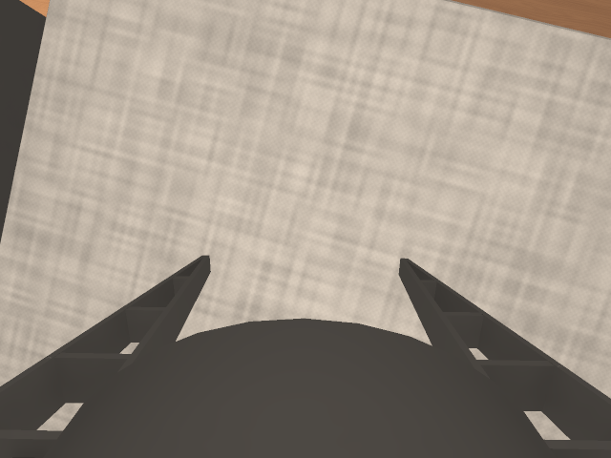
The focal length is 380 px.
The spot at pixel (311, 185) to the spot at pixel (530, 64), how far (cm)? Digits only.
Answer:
12.9
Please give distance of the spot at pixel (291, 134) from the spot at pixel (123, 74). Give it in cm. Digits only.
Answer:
10.2
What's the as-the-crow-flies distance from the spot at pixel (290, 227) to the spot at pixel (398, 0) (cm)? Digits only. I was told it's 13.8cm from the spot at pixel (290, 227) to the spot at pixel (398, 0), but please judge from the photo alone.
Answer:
13.3
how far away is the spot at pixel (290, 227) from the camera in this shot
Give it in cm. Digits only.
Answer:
21.2
